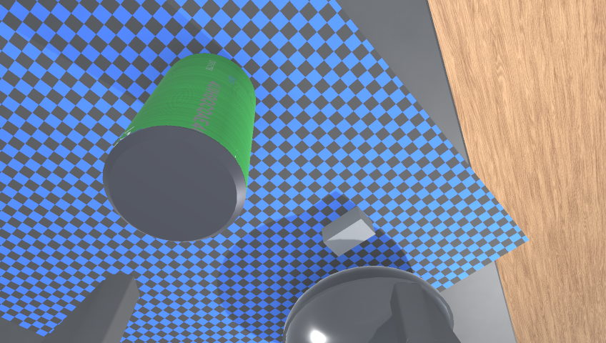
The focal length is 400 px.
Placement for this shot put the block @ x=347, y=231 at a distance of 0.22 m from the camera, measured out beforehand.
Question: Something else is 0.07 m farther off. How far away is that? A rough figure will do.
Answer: That comes to 0.29 m.

